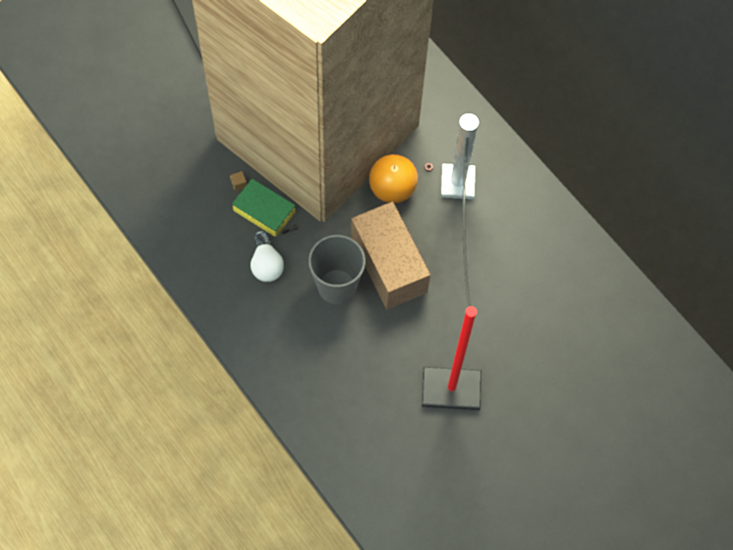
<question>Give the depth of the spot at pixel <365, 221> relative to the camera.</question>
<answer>It's 7.2 ft away.</answer>
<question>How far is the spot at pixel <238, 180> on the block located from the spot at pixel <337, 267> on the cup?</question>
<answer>Around 0.8 ft.</answer>
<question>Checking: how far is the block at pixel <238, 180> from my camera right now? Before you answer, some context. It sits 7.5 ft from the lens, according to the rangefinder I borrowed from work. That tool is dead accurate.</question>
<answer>You said it's 7.5 ft.</answer>
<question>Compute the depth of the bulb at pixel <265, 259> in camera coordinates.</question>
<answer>7.2 ft from the camera.</answer>
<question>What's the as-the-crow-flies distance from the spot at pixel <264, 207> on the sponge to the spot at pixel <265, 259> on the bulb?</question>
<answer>0.4 ft</answer>
